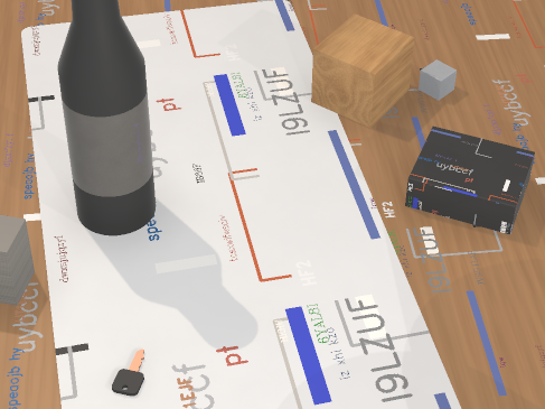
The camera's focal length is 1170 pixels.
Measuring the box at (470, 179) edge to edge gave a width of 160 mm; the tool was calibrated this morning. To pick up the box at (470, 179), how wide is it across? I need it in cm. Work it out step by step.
True size ≈ 16.0 cm (as stated)
Answer: 16.0 cm
